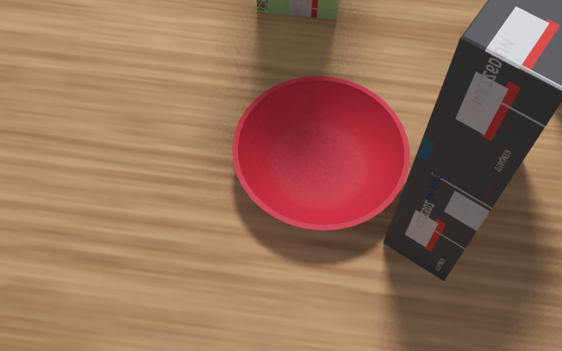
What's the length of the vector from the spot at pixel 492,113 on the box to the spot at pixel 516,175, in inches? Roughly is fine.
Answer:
7
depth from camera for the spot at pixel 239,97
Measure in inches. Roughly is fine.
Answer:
17
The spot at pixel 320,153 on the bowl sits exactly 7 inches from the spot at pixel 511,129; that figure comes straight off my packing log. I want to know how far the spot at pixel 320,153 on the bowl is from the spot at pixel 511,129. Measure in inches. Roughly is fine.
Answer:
7
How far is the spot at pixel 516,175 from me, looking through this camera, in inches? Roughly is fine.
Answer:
17
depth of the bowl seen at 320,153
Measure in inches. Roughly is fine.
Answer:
17
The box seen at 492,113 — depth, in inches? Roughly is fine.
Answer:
10
